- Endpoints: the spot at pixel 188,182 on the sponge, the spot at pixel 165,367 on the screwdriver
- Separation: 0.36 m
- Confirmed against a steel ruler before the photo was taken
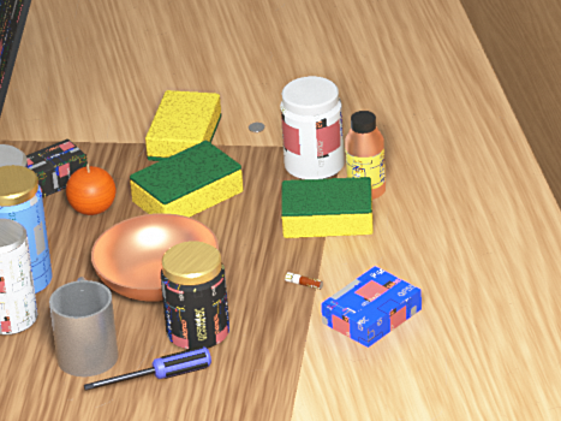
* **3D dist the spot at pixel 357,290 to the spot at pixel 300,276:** 0.1 m
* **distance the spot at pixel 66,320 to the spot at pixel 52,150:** 0.44 m
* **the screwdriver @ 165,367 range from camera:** 3.62 m
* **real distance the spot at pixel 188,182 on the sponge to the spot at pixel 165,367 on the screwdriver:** 0.36 m
